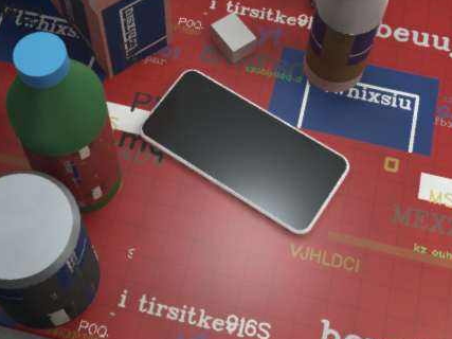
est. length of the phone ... 15 cm
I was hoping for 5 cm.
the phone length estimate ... 15 cm
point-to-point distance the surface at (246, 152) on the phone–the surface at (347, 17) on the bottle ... 13 cm
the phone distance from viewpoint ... 59 cm
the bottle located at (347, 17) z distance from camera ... 53 cm
